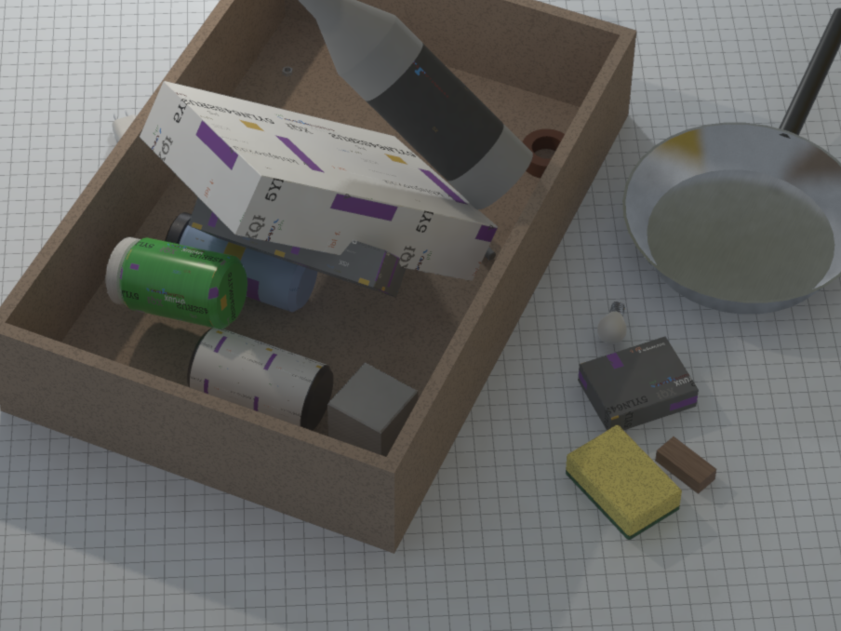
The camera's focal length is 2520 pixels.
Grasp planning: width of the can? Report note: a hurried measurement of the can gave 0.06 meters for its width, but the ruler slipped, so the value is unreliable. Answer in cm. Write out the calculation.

Distance ≈ 229.7 cm
Opposite edges: (250, 408), (271, 346)
Apparent span = √((271 − 250)² + (408 − 346)²) = 65 px
Actual span = distance × apparent span ÷ focal length = 229.7 × 65 ÷ 2520 = 5.9 cm
